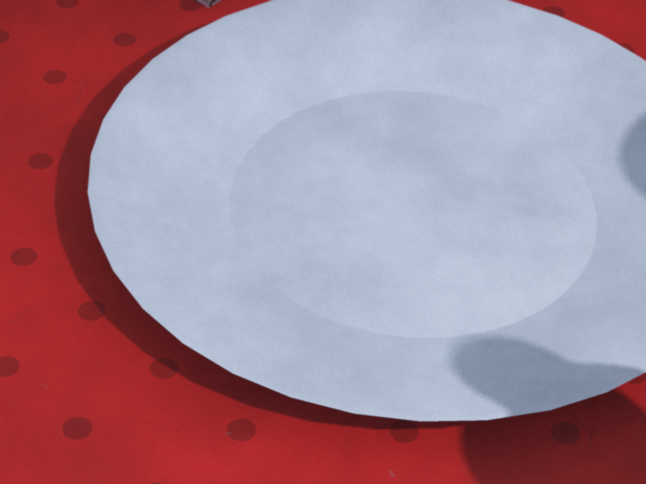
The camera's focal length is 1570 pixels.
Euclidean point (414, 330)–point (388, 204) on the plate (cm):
6.4
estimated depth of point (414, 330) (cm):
53.5
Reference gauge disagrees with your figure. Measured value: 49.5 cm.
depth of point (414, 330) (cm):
49.5
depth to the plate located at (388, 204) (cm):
53.8
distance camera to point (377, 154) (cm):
55.7
